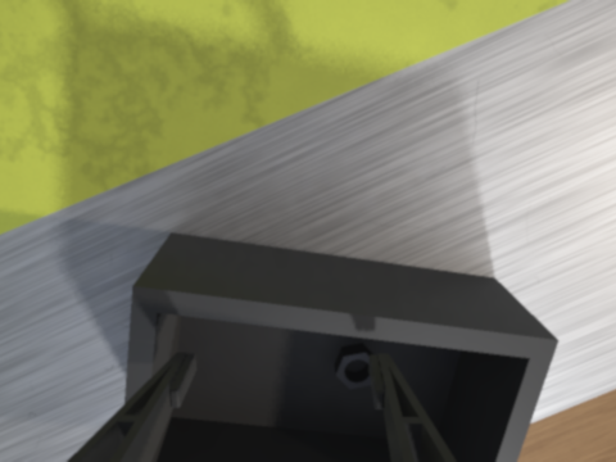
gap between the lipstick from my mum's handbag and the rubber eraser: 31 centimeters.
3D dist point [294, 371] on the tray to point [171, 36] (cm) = 11
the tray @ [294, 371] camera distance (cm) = 18
